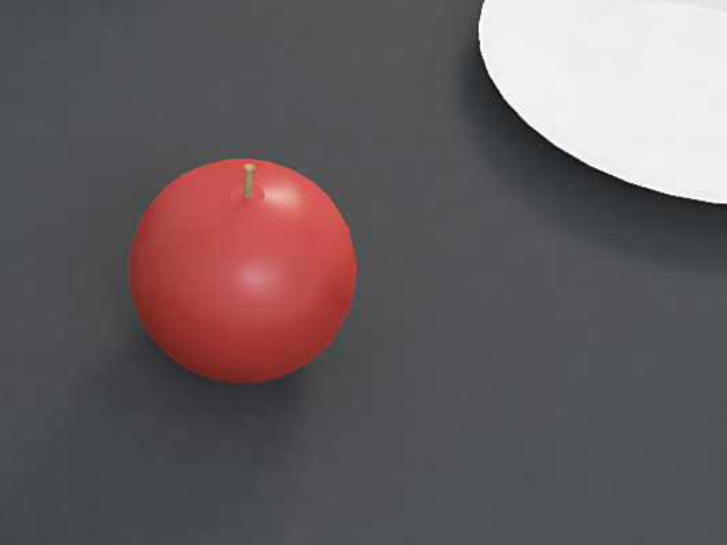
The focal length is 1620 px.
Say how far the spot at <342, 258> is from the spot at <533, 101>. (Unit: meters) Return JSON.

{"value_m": 0.133}

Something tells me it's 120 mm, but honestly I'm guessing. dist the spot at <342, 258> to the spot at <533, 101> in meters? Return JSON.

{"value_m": 0.133}

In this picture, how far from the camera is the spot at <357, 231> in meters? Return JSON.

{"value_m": 0.517}

